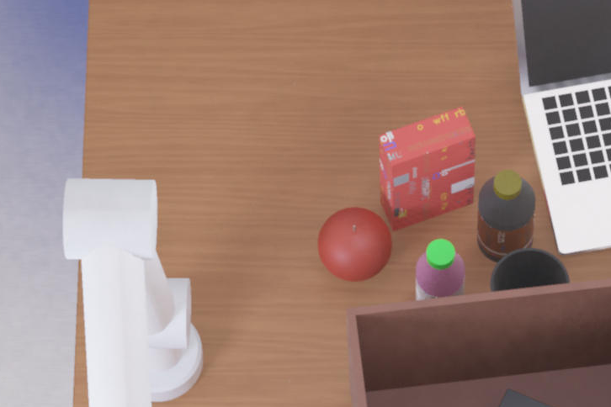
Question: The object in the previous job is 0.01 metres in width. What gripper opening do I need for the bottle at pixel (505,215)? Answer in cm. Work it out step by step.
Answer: Depth ≈ 410.8 cm
Edges: (478, 216), (533, 216)
Span in pixels = 533 - 478 = 55 px
Focal length ≈ 3790 px
Physical span = depth * span in pixels / focal length = 410.8 * 55 / 3790 = 6.0 cm
